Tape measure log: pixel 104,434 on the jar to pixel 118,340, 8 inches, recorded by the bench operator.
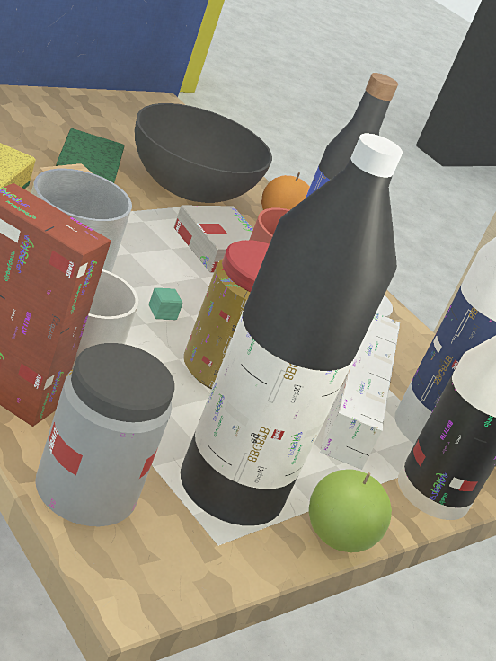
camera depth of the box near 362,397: 45 inches
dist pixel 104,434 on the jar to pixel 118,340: 8 inches
